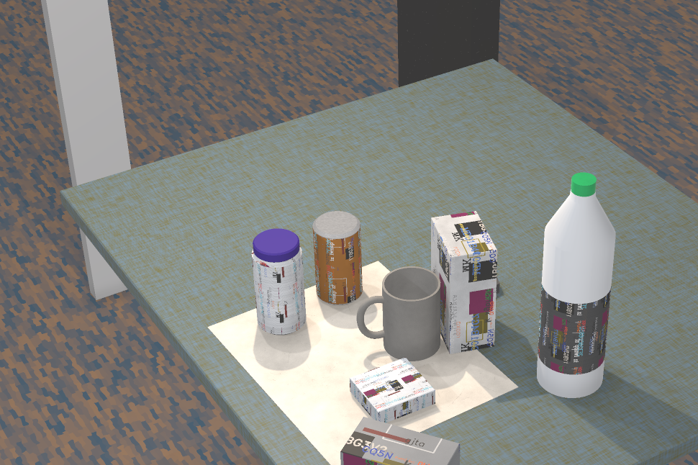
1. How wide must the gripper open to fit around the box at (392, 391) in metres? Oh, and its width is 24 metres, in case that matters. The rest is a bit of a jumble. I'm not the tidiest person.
It looks closer to 0.09 metres, so I'd double-check that 24 metres.
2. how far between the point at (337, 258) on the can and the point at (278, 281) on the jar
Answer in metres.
~0.1 metres.
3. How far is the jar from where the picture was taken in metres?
~1.96 metres.
